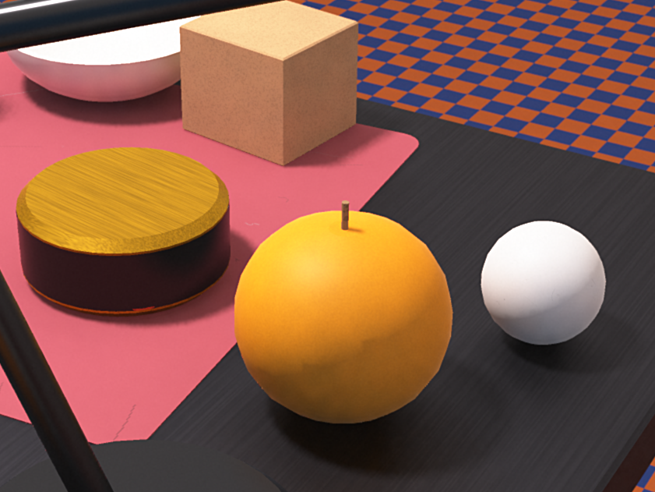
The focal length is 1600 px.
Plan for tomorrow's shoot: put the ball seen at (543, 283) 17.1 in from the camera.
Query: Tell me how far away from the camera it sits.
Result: 23 in.
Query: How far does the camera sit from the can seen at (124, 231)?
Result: 24.1 in.
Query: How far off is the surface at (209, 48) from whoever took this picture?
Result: 28.9 in.
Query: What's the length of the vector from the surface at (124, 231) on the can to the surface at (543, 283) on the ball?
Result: 6.3 in.
